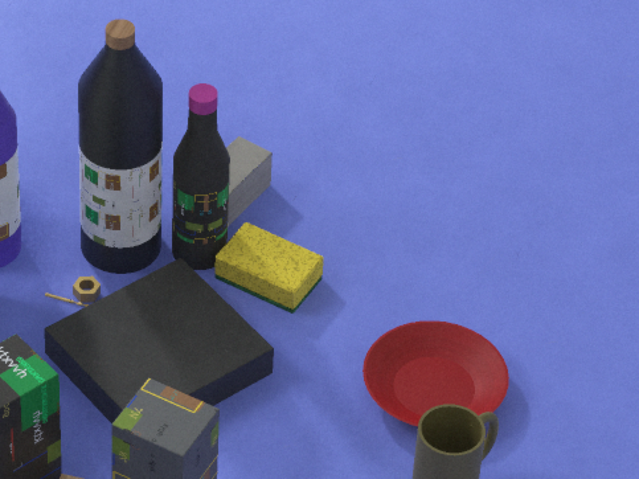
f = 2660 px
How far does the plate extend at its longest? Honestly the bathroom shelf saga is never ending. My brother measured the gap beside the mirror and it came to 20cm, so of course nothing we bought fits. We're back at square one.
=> 15cm.
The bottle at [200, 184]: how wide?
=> It's about 6cm across.
